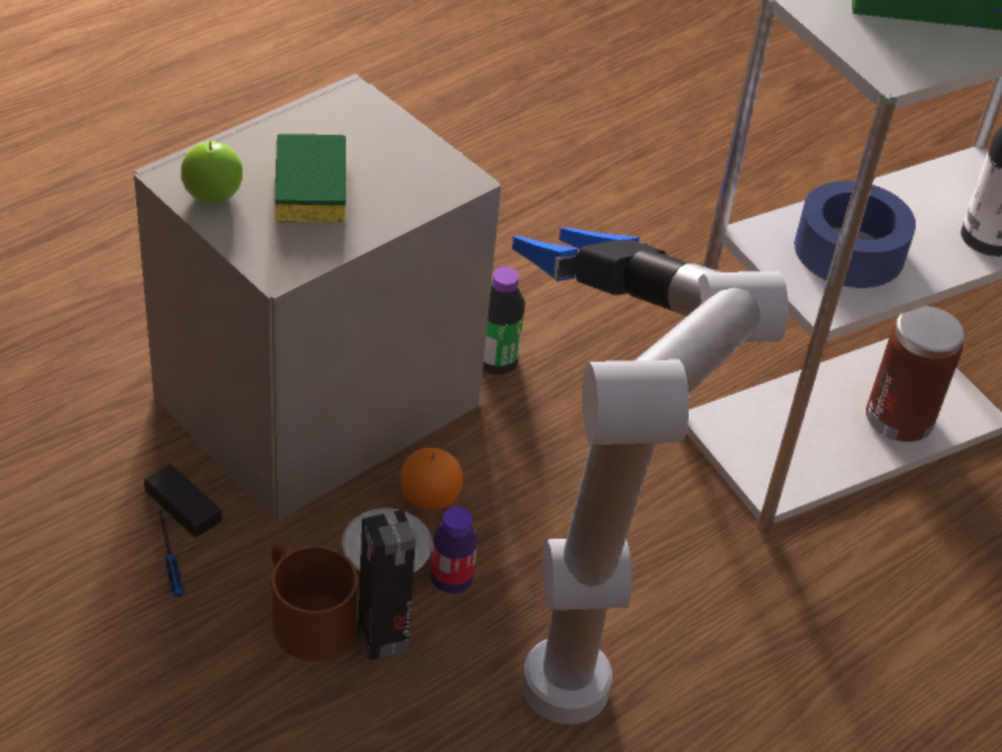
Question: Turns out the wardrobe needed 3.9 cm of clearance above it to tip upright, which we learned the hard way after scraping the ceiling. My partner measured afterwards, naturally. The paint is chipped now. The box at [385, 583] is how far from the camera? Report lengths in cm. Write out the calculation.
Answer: True span ≈ 5.1 cm
Edge pixels: (361, 584), (412, 586)
Span in the image = √((412 − 361)² + (586 − 584)²) = 51 px
Focal length ≈ 1740 px
Depth = focal length × true span / span in the image = 1740 × 5.1 / 51 = 174.0 cm
